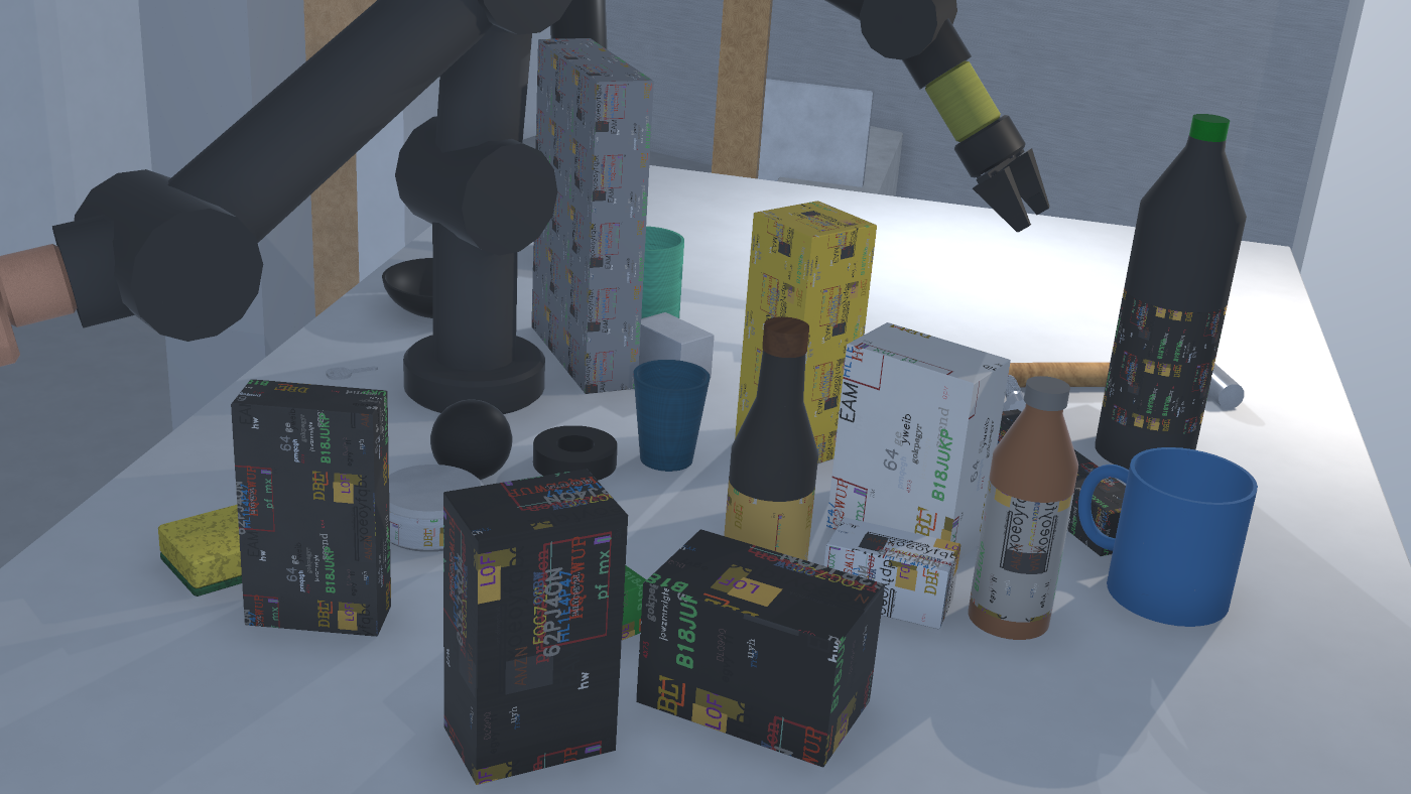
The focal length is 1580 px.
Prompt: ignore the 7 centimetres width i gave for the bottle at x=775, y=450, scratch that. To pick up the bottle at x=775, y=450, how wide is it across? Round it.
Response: Approximately 5 centimetres

